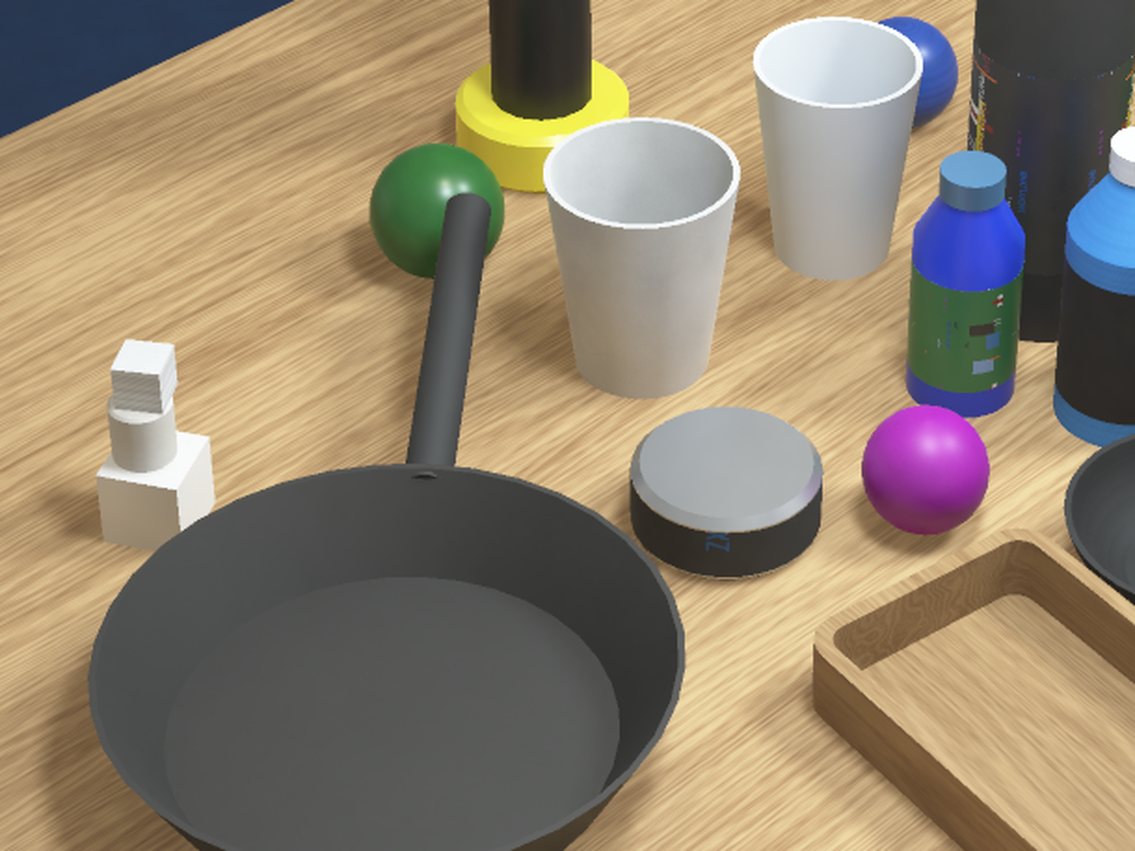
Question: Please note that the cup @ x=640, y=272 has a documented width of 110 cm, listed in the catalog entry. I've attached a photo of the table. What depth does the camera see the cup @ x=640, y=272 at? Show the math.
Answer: 110 cm can't be right, so I'll go by the picture.
Physical span ~ 7.6 cm
Edges: (559, 257), (724, 257)
Span in pixels = 724 - 559 = 165 px
Focal length ~ 3250 px
Distance = focal length * physical span / span in pixels = 3250 * 7.6 / 165 = 149.7 cm
